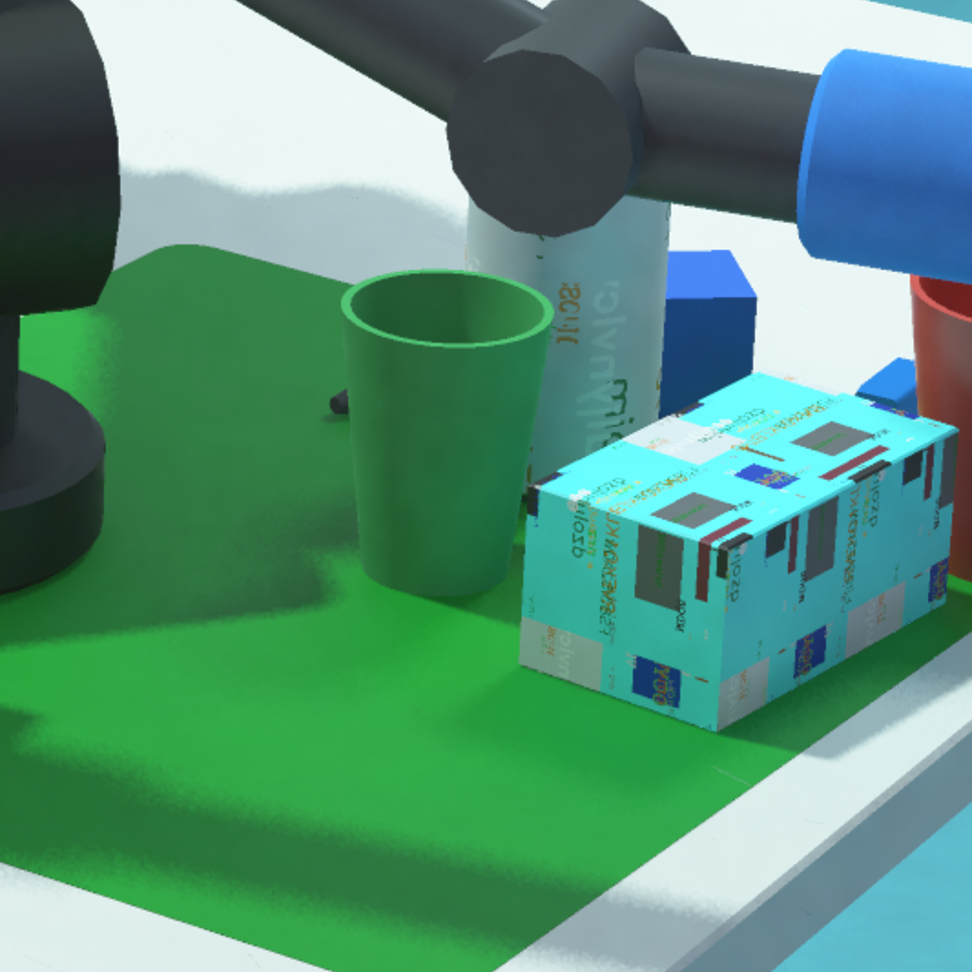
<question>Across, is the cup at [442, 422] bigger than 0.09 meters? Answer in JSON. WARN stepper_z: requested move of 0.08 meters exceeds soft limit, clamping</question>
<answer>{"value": false}</answer>
